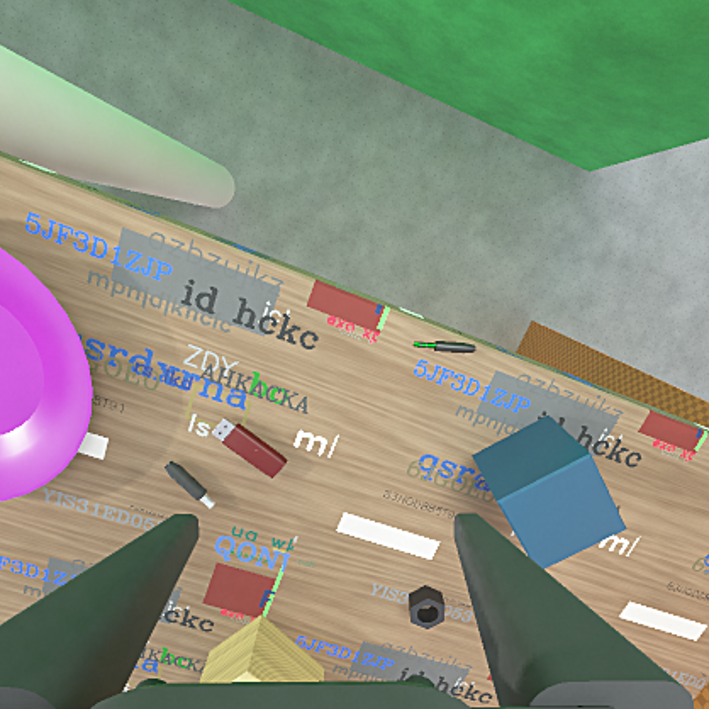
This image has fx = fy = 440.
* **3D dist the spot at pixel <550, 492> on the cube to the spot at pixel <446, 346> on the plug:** 10.4 cm
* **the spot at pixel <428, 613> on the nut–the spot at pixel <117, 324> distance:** 30.3 cm
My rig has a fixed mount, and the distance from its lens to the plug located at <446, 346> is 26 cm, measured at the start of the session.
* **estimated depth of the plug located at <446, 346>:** 26 cm
